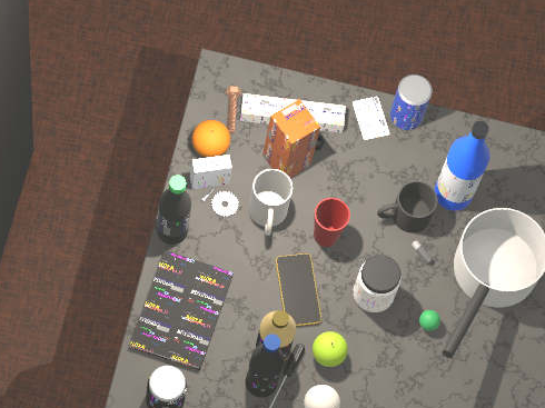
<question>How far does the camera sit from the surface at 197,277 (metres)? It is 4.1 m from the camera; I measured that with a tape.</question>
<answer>4.1 m.</answer>
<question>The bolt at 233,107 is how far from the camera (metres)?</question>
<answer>4.2 m.</answer>
